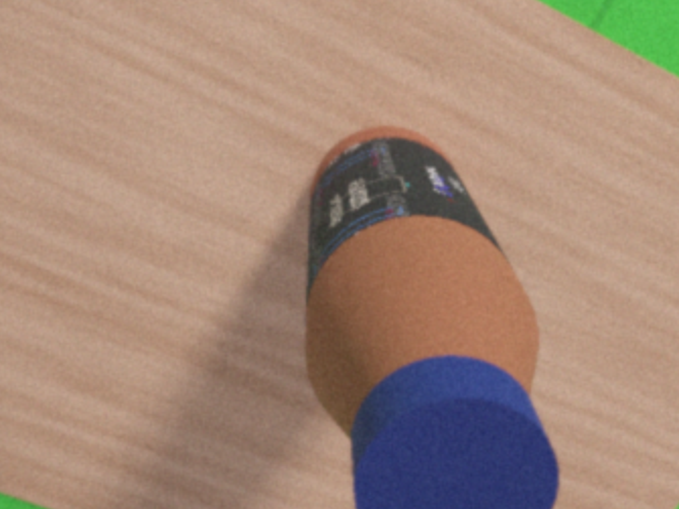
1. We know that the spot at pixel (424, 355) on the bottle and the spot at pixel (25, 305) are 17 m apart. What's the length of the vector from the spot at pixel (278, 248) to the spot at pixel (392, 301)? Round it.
12 cm.
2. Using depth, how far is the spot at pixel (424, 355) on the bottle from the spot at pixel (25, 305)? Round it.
17 m can't be right. It looks like about 17 cm.
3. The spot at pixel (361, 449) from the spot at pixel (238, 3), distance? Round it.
15 cm.
